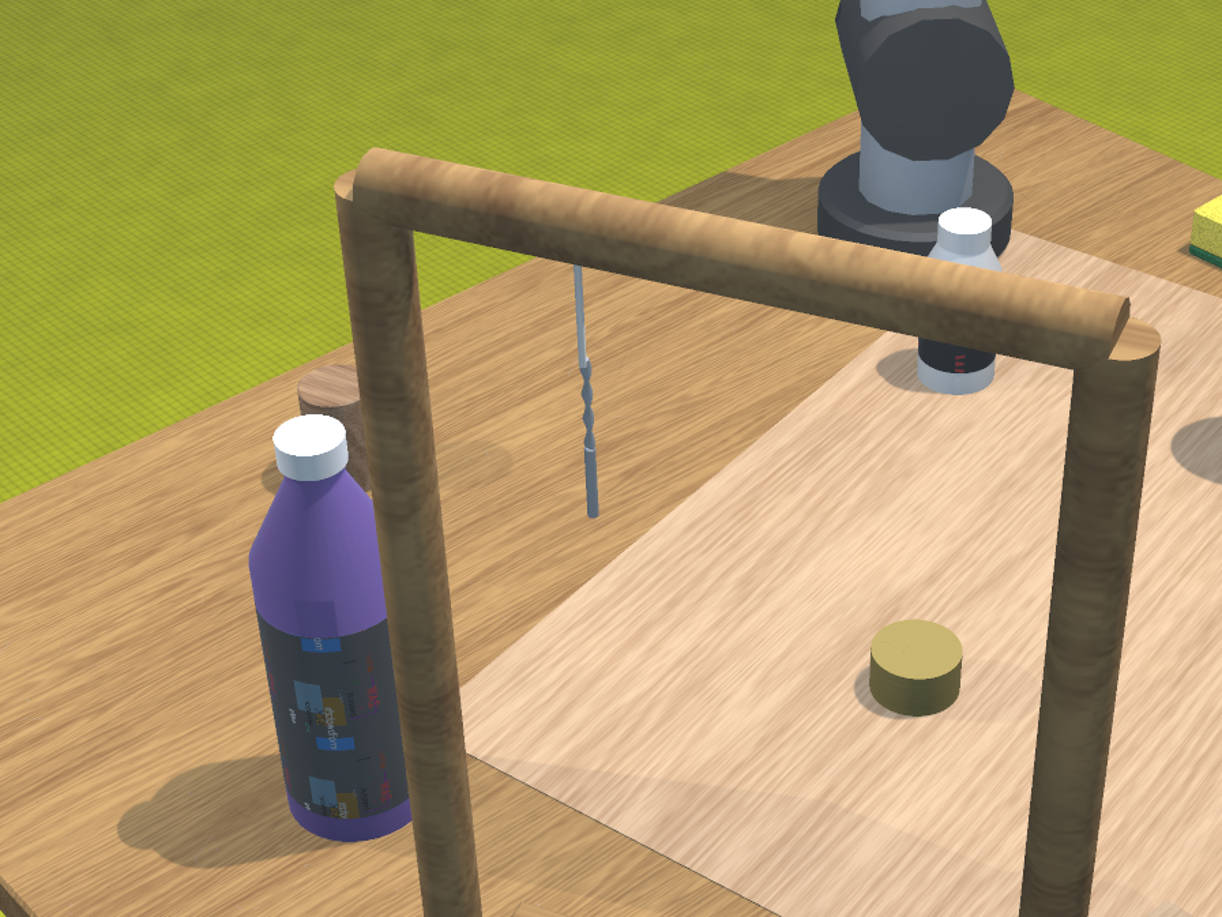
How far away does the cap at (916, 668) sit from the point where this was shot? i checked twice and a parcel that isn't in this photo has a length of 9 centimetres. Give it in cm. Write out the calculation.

True span: about 4.3 cm
Endpoints: (871, 665), (961, 670)
Span in the image = sqrt((961 - 871)^2 + (670 - 665)^2) = 90 px
Focal length: about 2320 px
Depth = focal length * true span / span in the image = 2320 * 4.3 / 90 = 110.8 cm
